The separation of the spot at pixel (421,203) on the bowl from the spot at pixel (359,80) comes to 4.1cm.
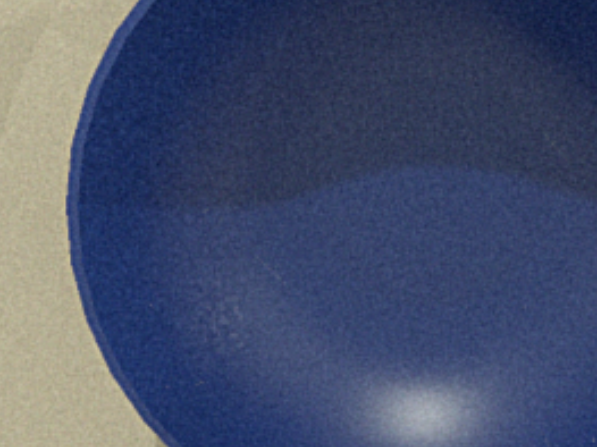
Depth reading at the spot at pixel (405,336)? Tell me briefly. 29.2cm from the camera.
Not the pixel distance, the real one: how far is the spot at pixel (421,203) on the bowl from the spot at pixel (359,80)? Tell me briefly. It comes to 4.1cm.
